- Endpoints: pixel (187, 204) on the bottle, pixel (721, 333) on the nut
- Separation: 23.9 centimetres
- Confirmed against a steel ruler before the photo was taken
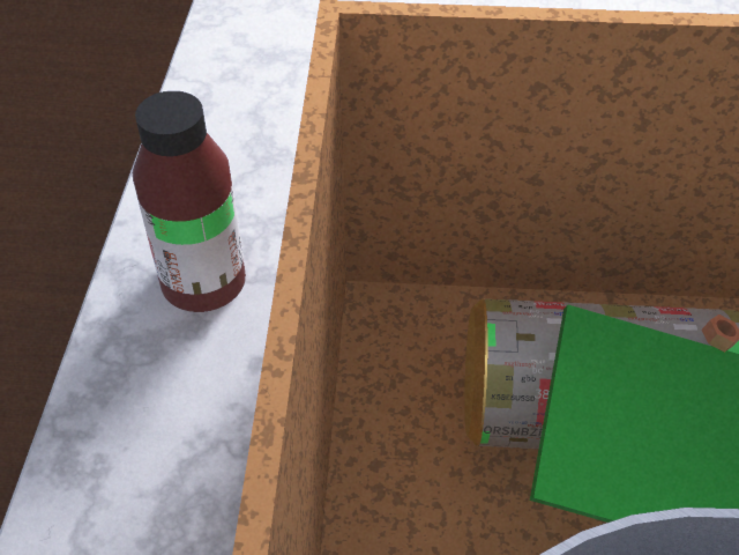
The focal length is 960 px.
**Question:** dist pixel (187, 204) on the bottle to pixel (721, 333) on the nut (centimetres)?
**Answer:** 23.9 centimetres.

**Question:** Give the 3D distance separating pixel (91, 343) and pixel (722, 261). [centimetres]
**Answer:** 32.2 centimetres.

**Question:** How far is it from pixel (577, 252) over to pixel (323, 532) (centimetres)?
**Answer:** 18.8 centimetres.

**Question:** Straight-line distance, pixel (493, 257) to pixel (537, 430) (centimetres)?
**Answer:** 11.2 centimetres.

